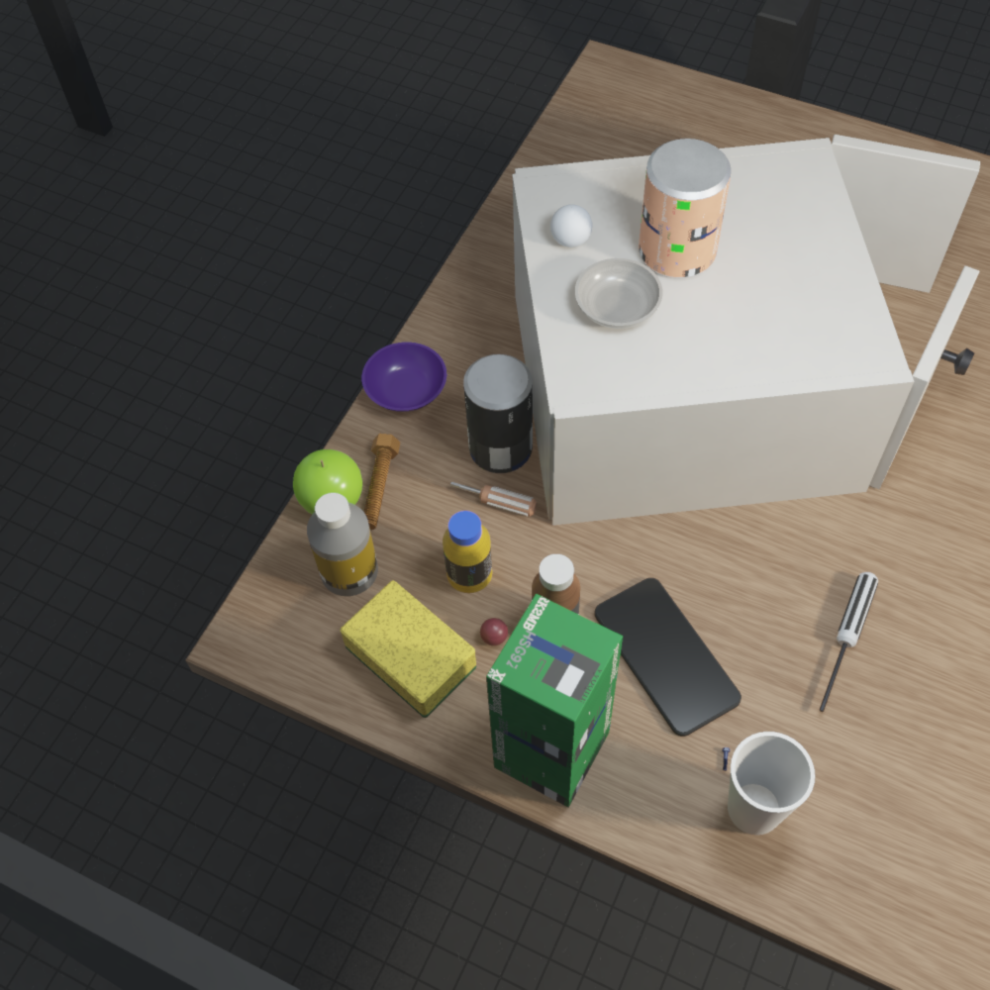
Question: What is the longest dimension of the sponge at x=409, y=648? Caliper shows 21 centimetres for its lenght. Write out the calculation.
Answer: True span = 21.0 cm (your figure)
No estimate is needed, so the answer is 21.0 cm.
